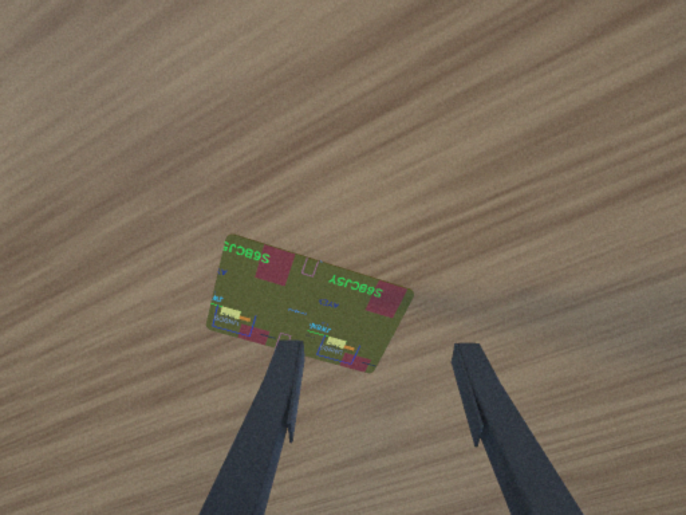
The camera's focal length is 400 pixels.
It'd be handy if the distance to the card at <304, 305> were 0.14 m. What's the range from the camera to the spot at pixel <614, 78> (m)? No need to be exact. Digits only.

0.14

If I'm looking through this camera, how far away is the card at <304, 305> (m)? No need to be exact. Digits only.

0.18

